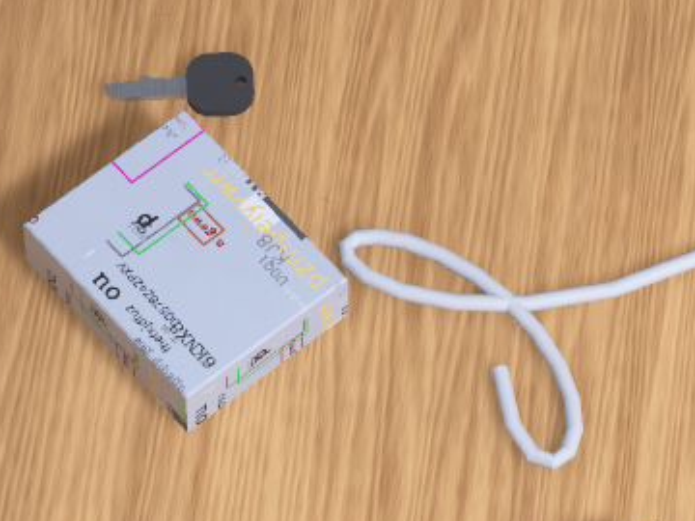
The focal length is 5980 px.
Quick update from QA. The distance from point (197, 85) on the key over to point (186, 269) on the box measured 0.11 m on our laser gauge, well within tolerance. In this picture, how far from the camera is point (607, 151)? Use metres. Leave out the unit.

2.59

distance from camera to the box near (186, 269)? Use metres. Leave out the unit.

2.52

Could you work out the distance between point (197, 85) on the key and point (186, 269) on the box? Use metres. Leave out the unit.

0.11

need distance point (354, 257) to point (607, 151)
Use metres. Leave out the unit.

0.12

